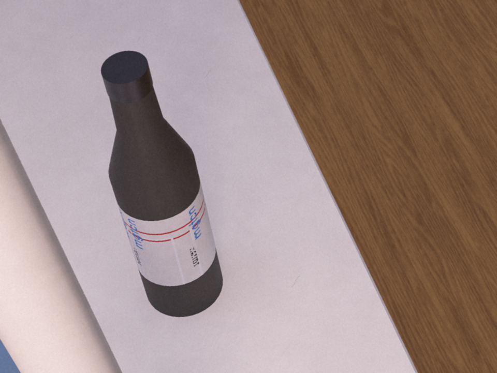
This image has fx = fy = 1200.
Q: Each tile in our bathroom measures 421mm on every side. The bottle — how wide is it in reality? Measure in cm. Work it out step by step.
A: Distance from the camera ≈ 81.6 cm
Endpoints: (114, 196), (197, 170)
Size in pixels = √((197 - 114)² + (196 - 170)²) = 87 px
Actual size = distance from the camera · size in pixels / focal length = 81.6 · 87 / 1200 = 5.9 cm
